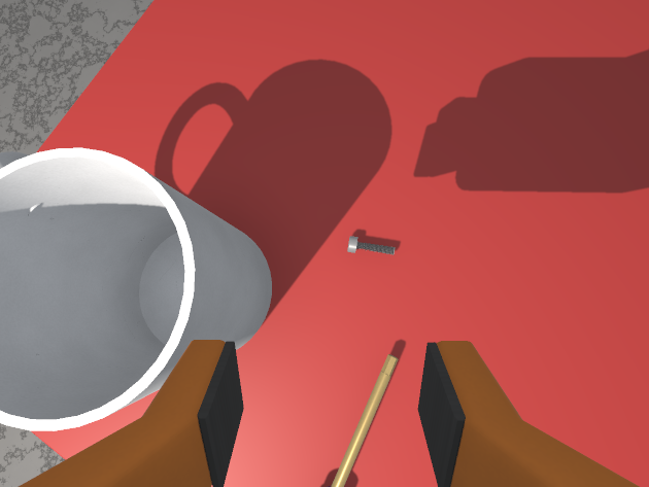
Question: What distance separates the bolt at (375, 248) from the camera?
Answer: 21.1 centimetres

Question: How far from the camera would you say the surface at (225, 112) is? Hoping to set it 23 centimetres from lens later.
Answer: 23.4 centimetres

